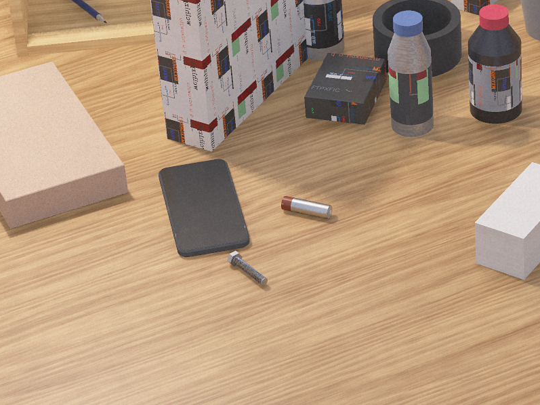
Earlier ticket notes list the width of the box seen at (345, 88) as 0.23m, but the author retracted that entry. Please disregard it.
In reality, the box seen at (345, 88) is 0.07m wide.
